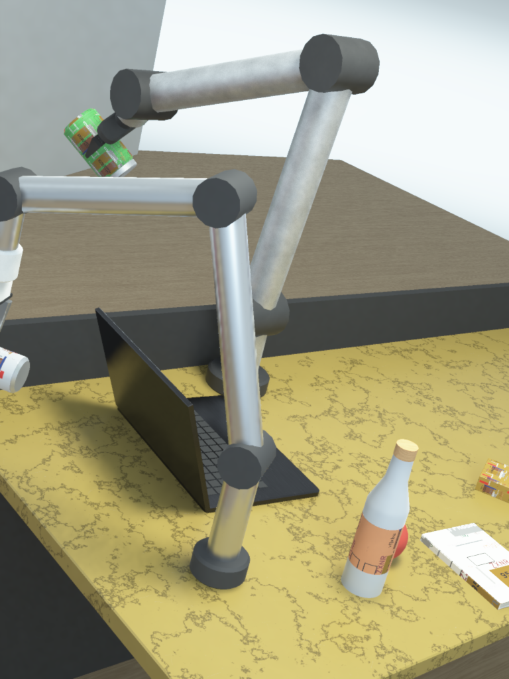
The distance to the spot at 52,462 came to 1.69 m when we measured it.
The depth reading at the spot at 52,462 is 1.69 m.
